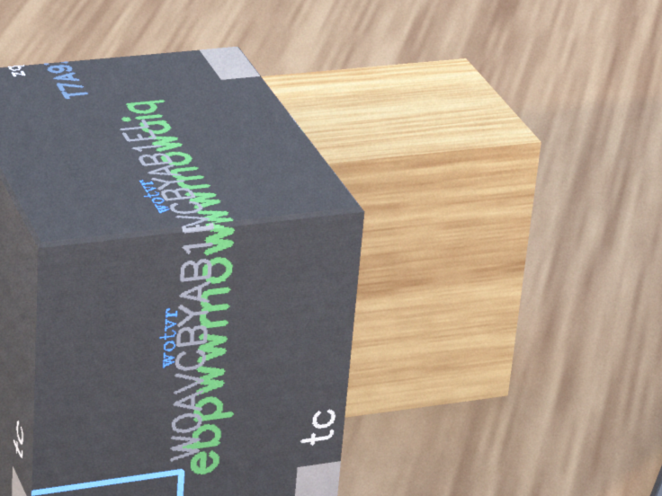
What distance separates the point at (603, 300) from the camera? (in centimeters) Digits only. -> 75.8
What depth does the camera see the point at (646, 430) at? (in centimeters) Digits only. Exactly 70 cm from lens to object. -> 70
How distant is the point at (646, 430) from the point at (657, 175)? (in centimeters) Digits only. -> 14.9
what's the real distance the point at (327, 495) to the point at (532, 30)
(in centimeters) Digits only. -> 39.1
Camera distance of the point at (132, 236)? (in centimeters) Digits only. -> 50.7
